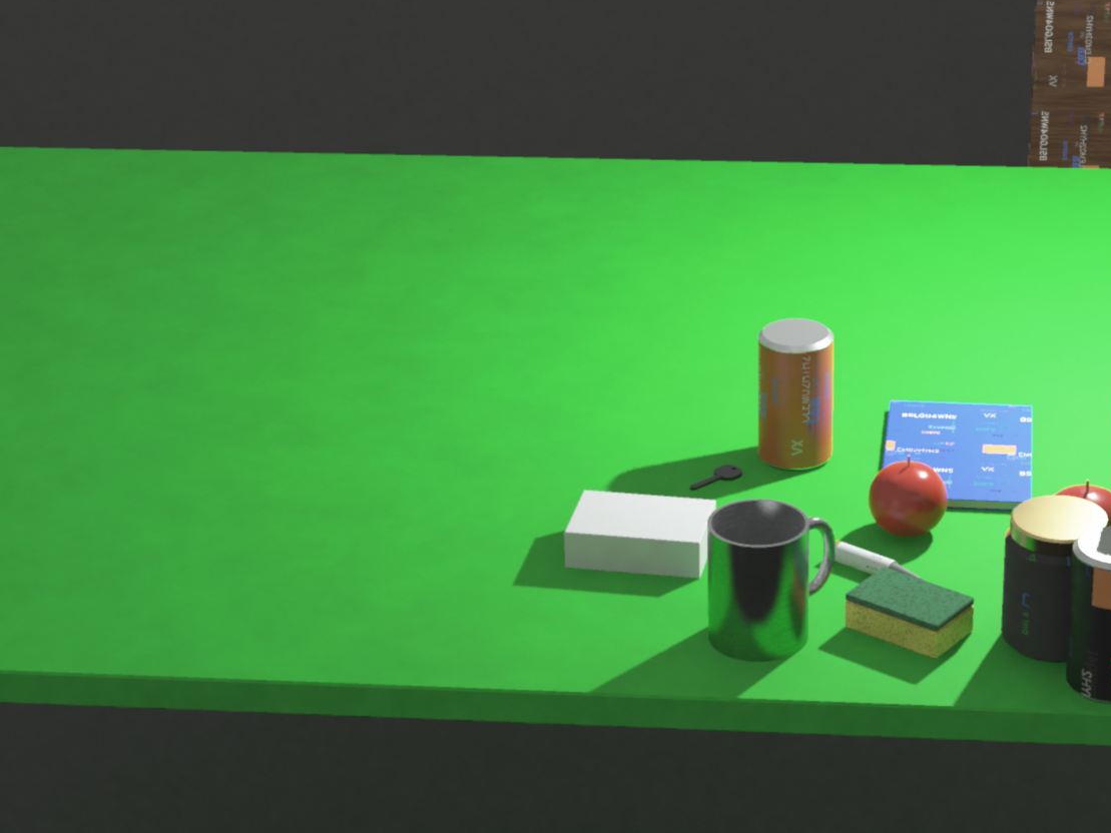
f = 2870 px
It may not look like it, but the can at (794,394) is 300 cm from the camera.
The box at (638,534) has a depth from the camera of 284 cm.
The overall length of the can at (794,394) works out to 16 cm.
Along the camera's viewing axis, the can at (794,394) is 300 cm out.
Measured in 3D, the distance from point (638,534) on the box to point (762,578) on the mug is 22 cm.
